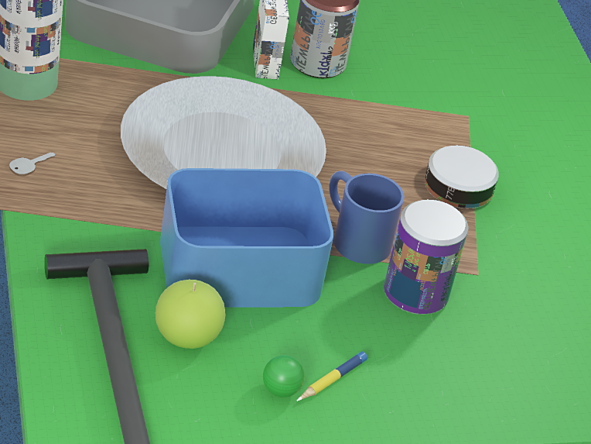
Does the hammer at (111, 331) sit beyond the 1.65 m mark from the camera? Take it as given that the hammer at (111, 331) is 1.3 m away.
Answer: nope
